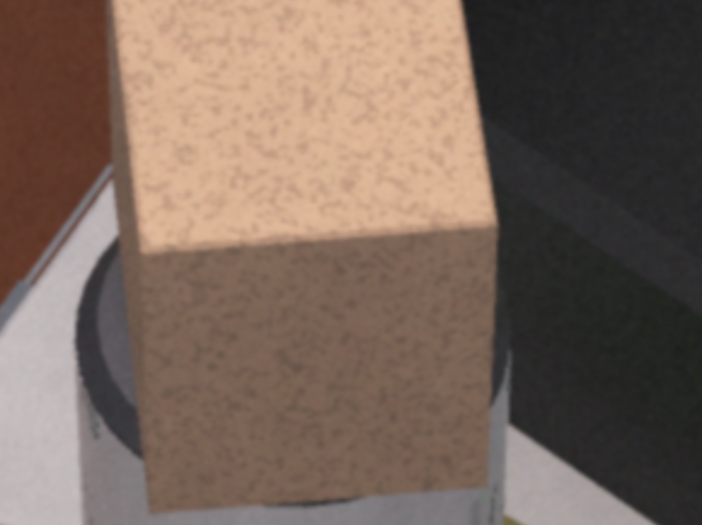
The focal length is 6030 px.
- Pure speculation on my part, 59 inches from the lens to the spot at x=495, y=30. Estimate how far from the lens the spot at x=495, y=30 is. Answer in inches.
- 53.3 inches
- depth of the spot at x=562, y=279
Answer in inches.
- 48.6 inches
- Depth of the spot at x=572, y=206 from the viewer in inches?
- 48.2 inches
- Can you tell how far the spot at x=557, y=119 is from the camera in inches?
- 52.6 inches
